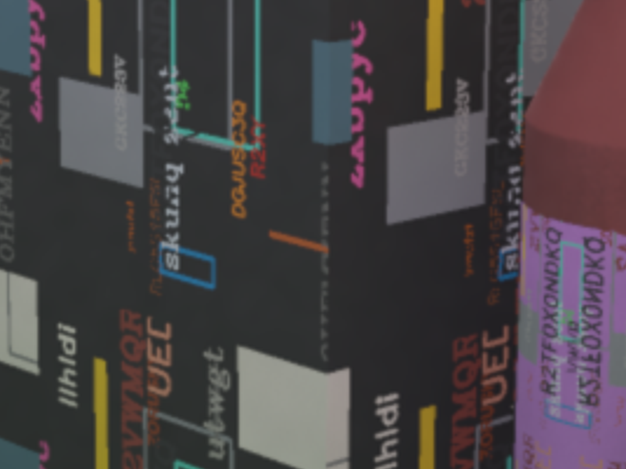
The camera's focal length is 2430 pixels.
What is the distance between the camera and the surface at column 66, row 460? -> 612 mm
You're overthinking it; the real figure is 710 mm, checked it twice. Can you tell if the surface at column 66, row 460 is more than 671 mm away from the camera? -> yep
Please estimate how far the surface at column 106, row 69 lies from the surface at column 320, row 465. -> 125 mm
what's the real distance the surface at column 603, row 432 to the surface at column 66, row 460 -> 186 mm
